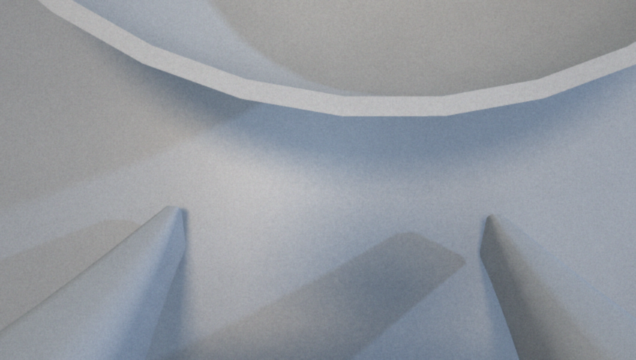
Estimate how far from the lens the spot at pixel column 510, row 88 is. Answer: 8 cm.
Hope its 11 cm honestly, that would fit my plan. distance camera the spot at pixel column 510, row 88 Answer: 8 cm.
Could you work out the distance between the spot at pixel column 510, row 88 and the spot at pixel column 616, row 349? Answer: 5 cm.
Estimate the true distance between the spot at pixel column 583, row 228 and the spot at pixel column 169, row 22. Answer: 12 cm.
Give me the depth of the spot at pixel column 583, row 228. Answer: 15 cm.
